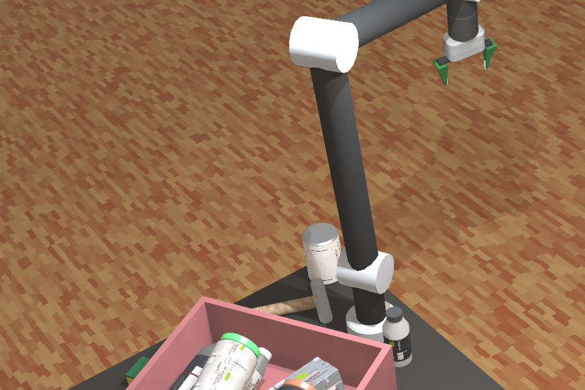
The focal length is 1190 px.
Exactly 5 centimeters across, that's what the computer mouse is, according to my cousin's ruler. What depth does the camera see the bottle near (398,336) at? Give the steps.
Actual span ≈ 4.8 cm
Edges: (384, 338), (409, 335)
Span in the image = sqrt((409 - 384)^2 + (338 - 335)^2) = 25 px
Depth = focal length * actual span / span in the image = 1190 * 4.8 / 25 = 228.5 cm
